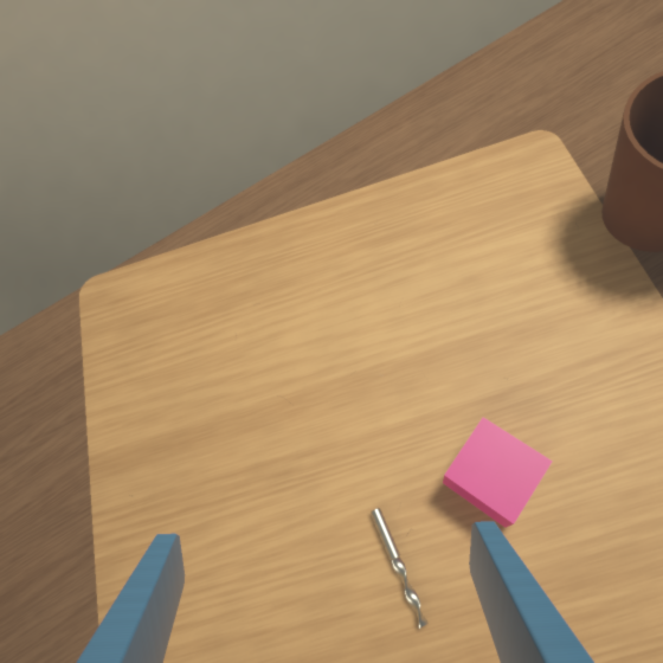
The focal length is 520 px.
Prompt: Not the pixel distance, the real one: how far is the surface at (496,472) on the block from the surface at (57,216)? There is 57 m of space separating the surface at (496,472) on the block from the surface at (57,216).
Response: It looks closer to 56.9 cm, so I'd double-check that 57 m.

